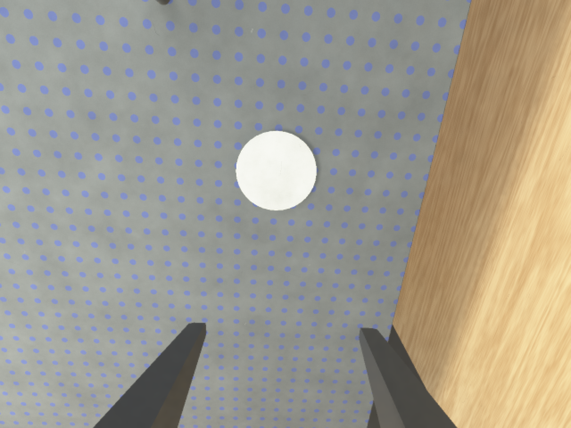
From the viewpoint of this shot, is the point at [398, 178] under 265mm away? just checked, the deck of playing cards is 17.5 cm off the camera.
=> No.
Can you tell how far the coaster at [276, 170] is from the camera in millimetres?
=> 358mm.
